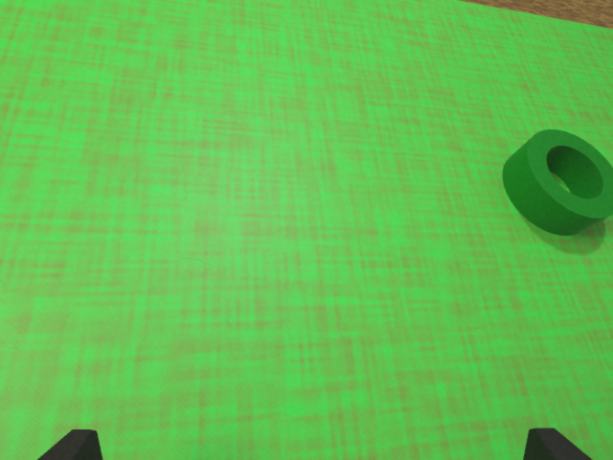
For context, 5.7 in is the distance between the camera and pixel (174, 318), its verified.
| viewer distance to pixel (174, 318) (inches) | 5.7 |
